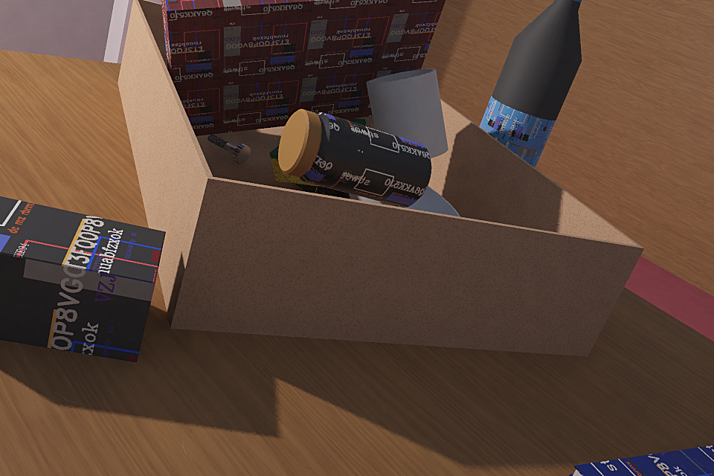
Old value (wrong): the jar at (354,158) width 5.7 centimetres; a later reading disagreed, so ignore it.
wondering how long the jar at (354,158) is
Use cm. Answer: 13.5 centimetres
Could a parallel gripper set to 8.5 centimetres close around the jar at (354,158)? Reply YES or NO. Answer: YES
